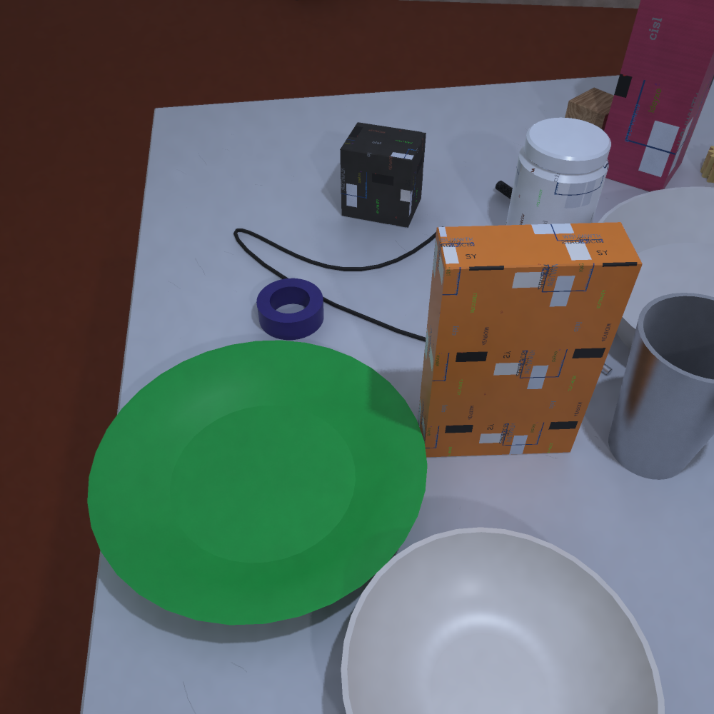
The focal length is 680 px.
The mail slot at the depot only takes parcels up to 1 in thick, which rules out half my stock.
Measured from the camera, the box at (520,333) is 14.9 in away.
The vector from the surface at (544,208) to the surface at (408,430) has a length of 9.1 in.
